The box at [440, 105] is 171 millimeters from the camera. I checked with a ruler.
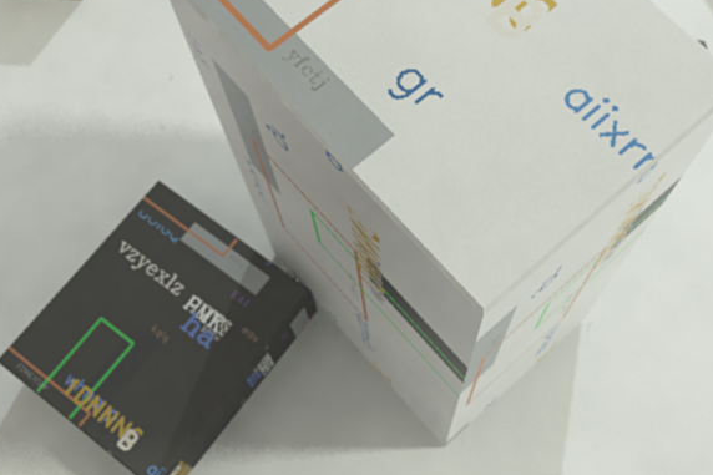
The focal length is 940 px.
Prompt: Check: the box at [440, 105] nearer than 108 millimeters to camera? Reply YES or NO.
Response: NO.

